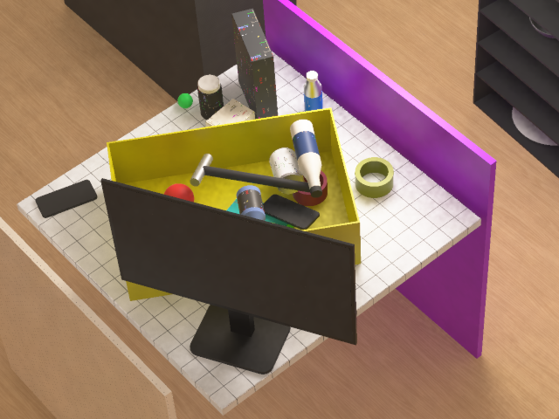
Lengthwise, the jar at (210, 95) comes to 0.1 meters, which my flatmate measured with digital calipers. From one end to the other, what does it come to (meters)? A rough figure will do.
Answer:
0.1 meters
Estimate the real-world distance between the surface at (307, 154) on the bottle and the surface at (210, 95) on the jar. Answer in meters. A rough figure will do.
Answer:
0.4 meters
